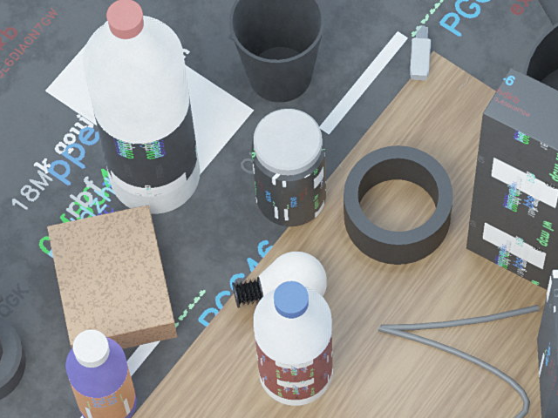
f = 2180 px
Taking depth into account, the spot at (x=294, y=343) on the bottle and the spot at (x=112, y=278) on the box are 0.23m apart.
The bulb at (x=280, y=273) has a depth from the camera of 2.01m.
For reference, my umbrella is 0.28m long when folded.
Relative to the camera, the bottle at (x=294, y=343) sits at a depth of 1.88m.
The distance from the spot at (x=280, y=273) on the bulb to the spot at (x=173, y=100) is 0.2m.
